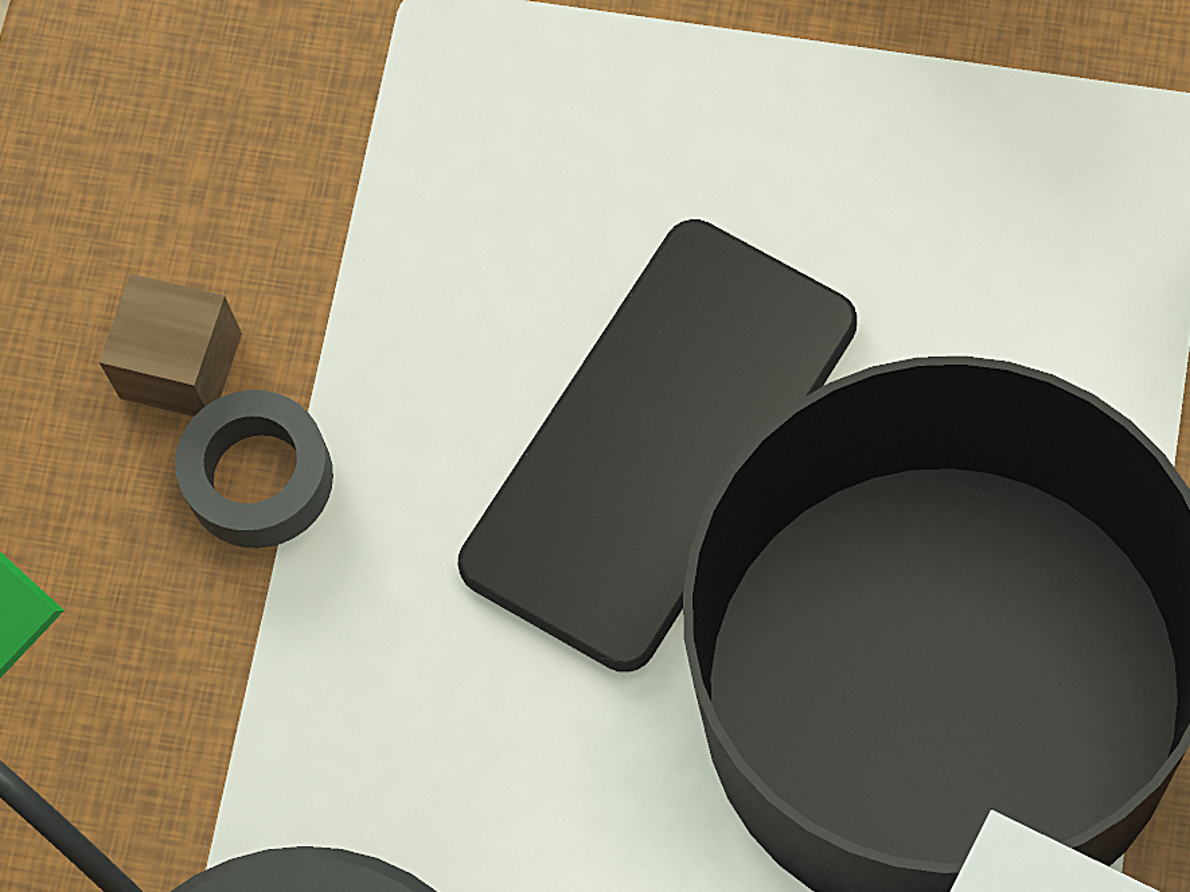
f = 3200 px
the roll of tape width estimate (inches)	2
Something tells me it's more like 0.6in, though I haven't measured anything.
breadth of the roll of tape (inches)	2
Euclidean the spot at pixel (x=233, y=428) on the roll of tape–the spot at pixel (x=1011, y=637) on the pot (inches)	11
